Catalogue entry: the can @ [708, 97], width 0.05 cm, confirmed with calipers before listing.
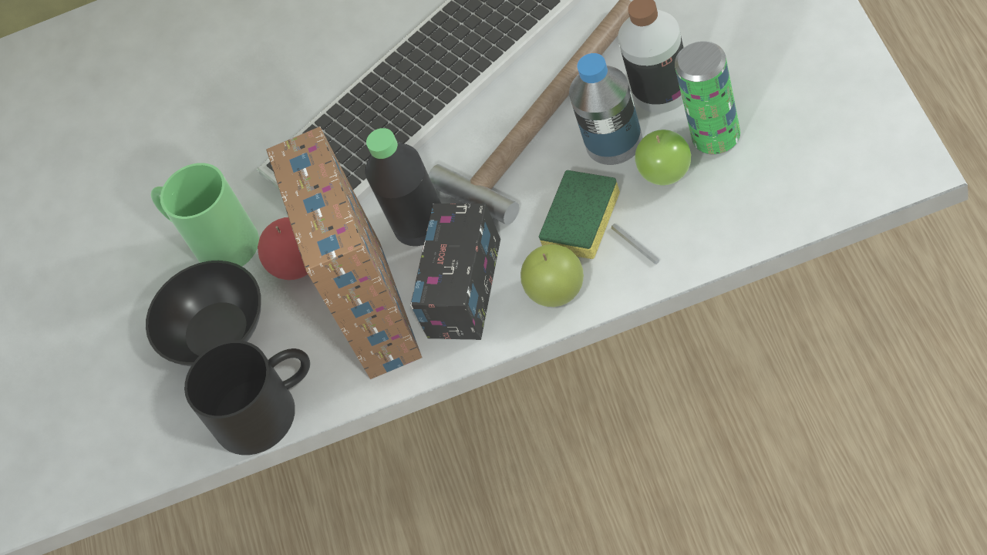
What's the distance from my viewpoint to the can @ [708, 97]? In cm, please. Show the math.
0.05 cm can't be right, so I'll go by the picture.
Actual size ≈ 5.2 cm
Edges: (683, 103), (732, 92)
Size in pixels = sqrt((732 - 683)^2 + (103 - 92)^2) = 50 px
Focal length ≈ 1740 px
Distance = focal length * actual size / size in pixels = 1740 * 5.2 / 50 = 181.0 cm
